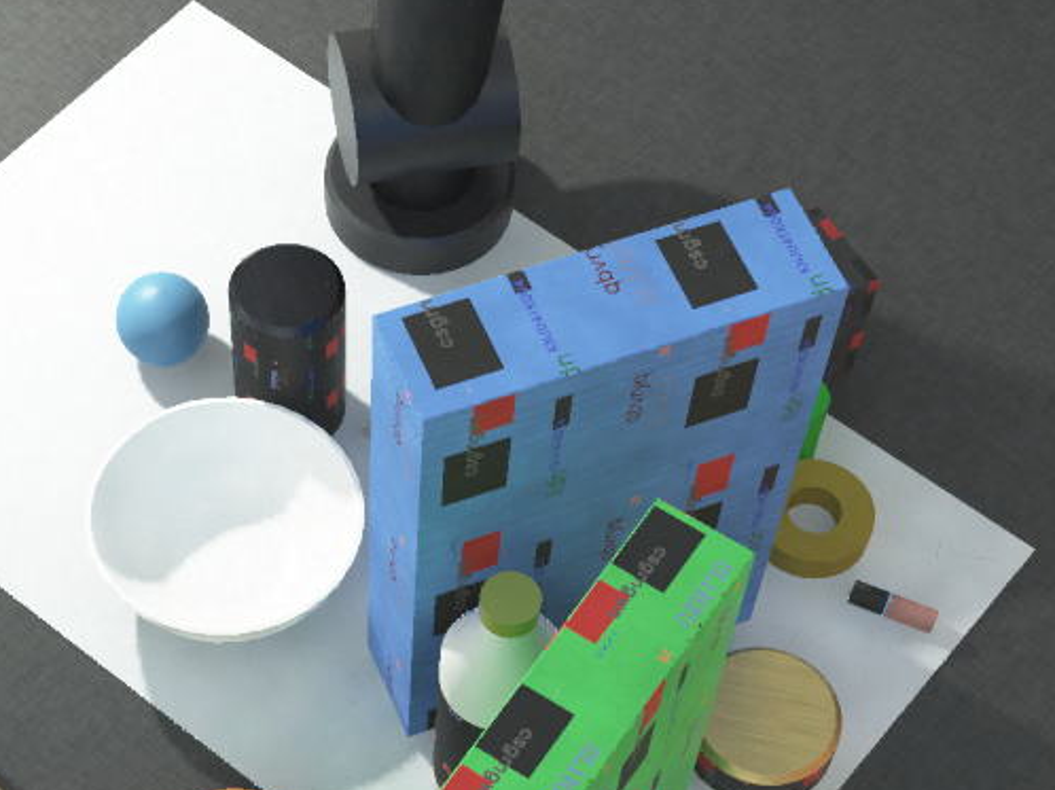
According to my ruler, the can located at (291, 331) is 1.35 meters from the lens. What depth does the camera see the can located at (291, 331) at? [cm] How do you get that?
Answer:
Depth = 135.0 cm (as stated)
No estimate is needed, so the answer is 135.0 cm.
